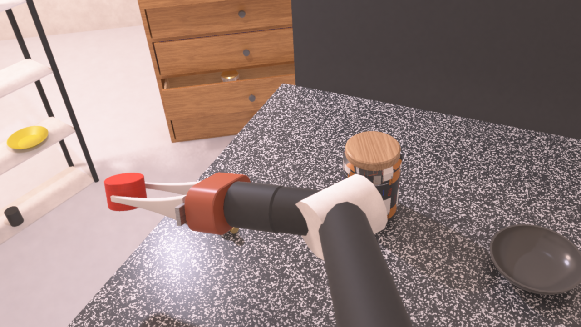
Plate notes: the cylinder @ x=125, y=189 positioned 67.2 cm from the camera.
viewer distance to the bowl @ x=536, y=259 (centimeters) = 74
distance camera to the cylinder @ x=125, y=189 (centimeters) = 67.2
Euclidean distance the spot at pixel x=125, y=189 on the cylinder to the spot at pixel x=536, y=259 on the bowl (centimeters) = 57.3
